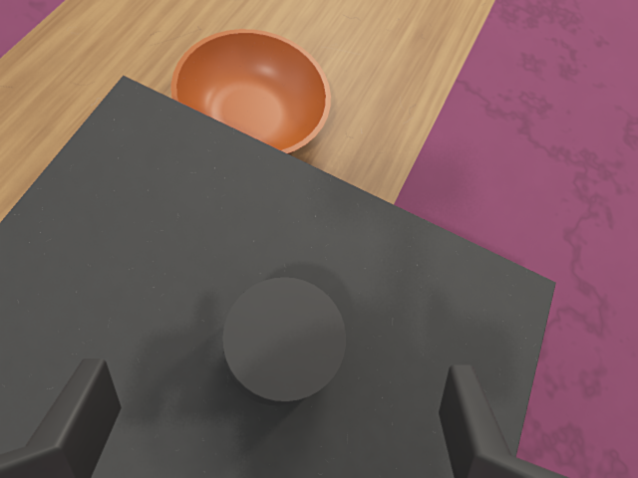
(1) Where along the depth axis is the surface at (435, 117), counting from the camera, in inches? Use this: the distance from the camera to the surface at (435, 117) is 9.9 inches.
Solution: 9.9 inches
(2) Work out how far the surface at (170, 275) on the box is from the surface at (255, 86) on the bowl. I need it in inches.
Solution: 4.8 inches
